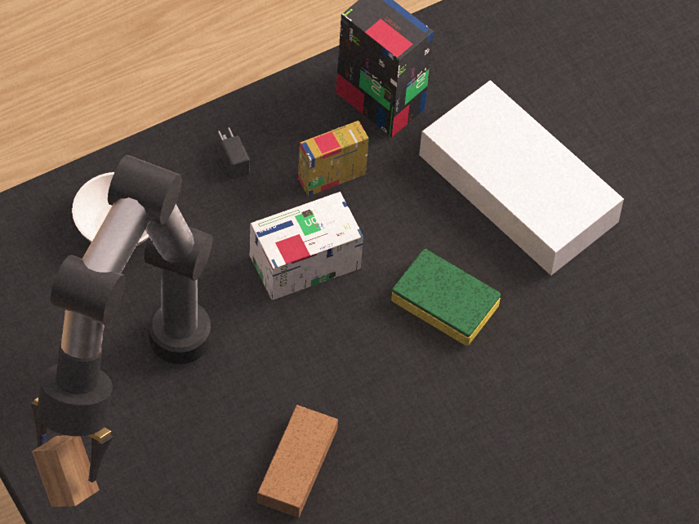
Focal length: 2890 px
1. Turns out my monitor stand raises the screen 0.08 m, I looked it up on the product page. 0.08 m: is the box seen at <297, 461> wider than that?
No.
